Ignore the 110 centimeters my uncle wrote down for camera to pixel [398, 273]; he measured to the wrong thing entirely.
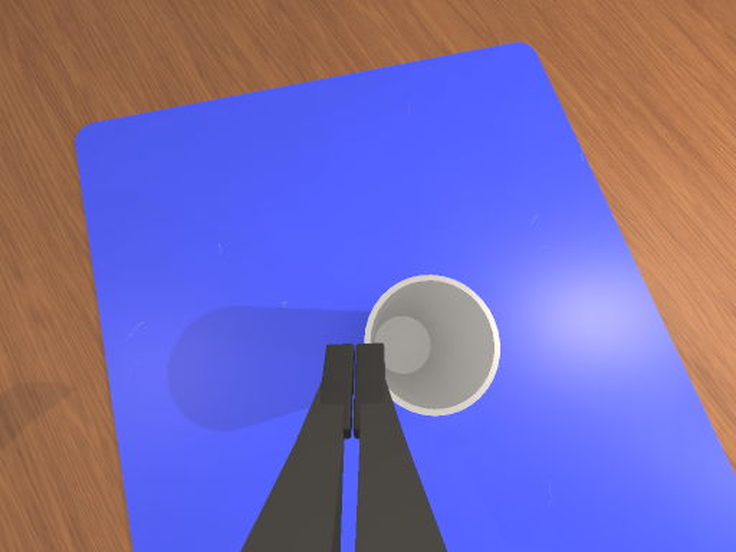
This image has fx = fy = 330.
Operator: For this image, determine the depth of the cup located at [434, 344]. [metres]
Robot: It's roughly 0.24m from the lens.
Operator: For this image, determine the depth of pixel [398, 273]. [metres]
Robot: Roughly 0.261m from the viewpoint.
